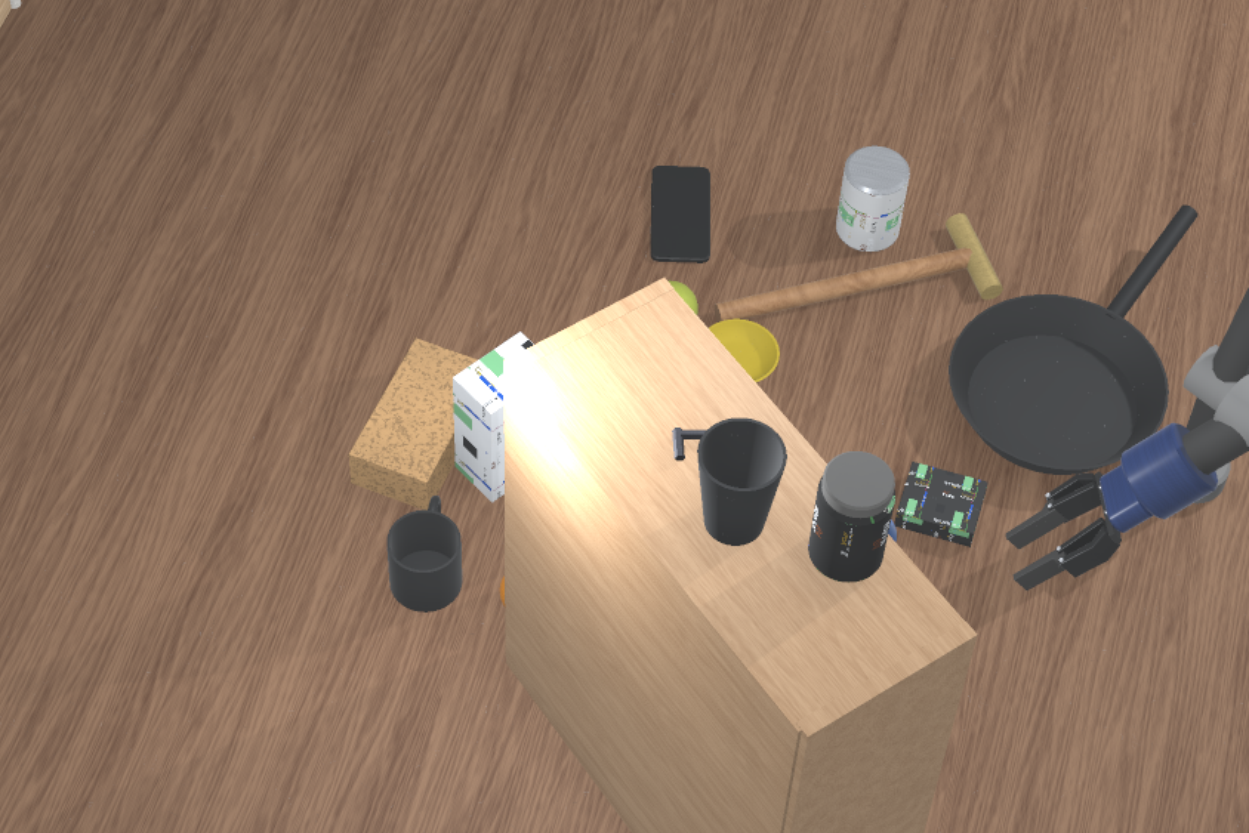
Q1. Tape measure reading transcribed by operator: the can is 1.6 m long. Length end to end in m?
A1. 1.6 m can't be right. It looks like about 0.12 m.

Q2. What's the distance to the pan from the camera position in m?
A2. The depth is 2.94 m.

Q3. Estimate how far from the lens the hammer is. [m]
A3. Depth: 3 m.

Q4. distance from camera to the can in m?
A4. Its depth is about 2.97 m.

